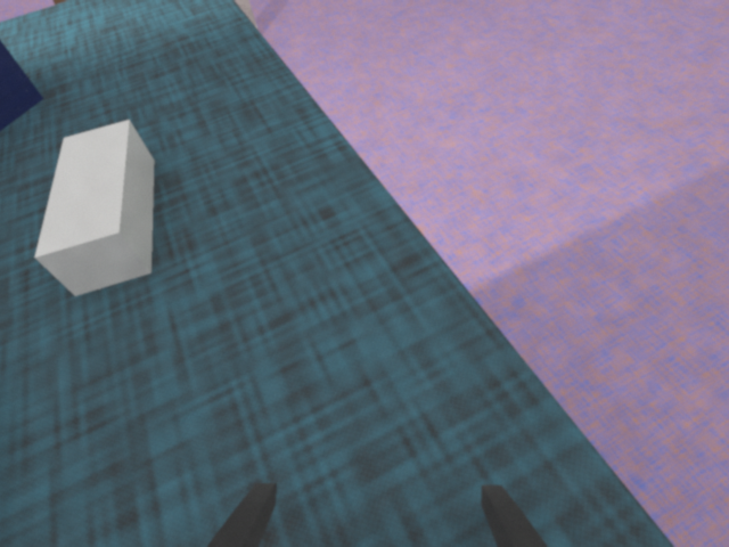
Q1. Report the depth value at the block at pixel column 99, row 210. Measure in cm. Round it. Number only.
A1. 24

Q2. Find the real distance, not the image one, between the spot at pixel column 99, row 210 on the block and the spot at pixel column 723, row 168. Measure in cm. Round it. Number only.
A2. 148

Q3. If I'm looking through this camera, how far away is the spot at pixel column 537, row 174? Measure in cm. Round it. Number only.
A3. 133

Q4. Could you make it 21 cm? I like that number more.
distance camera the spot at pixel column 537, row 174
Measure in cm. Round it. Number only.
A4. 133

